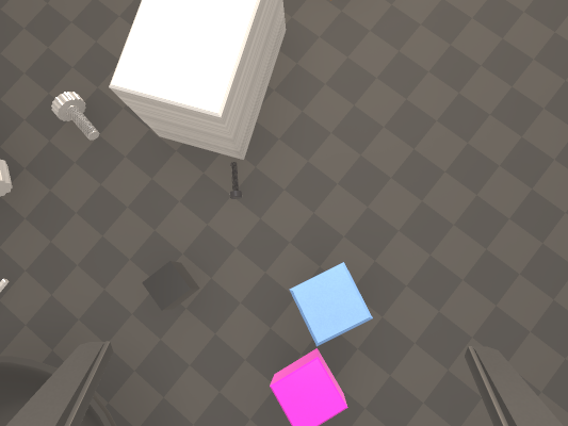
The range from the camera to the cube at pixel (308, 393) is 208mm.
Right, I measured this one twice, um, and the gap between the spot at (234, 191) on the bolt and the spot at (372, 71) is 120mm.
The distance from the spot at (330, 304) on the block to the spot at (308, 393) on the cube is 48mm.
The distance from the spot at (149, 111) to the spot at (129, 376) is 157mm.
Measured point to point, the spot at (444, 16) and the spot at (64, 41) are 260mm apart.
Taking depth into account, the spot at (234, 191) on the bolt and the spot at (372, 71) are 120mm apart.
